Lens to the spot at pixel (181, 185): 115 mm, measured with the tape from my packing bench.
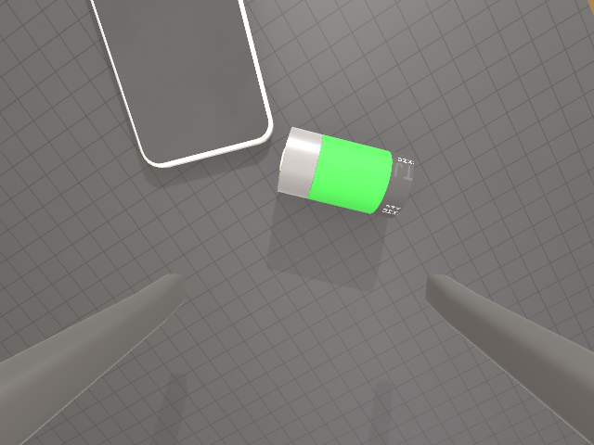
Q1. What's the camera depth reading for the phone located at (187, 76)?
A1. roughly 102 mm

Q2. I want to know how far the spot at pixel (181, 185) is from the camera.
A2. 115 mm

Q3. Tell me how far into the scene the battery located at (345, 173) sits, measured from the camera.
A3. roughly 90 mm

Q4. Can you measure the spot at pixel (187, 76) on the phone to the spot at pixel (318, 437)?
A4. roughly 174 mm

